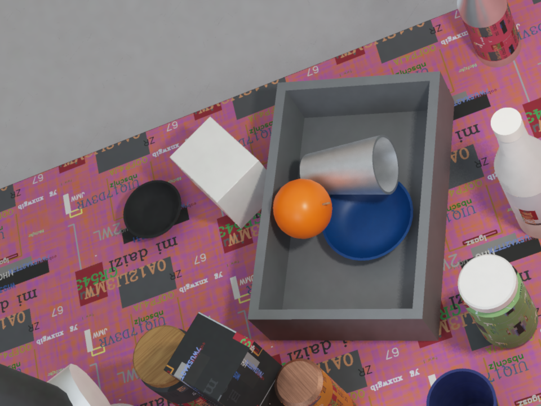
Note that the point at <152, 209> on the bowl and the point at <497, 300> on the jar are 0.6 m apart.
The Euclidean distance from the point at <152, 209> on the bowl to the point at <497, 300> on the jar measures 0.6 m.
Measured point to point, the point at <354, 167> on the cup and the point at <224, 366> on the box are 0.4 m apart.
